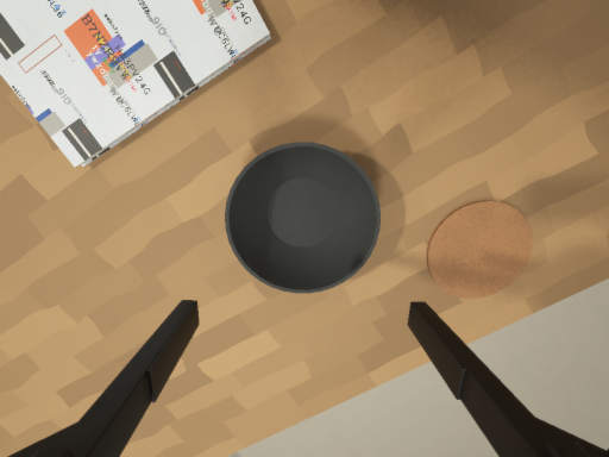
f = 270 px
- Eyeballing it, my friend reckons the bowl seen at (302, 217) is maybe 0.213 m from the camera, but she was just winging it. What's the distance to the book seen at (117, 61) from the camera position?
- 0.199 m.
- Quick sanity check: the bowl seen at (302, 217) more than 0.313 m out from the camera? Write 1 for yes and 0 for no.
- 0
